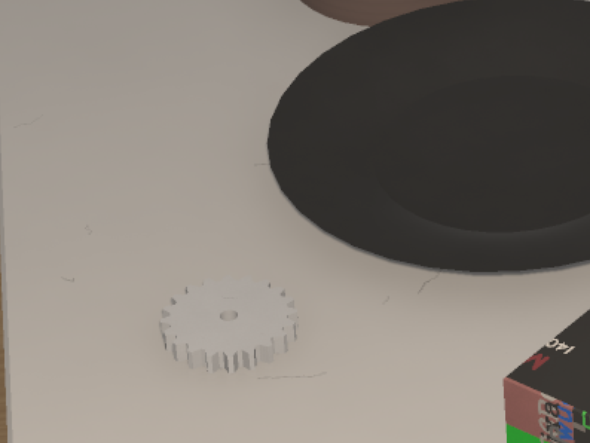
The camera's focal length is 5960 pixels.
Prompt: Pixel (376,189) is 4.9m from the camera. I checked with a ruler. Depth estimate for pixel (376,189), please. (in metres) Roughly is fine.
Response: 4.9m

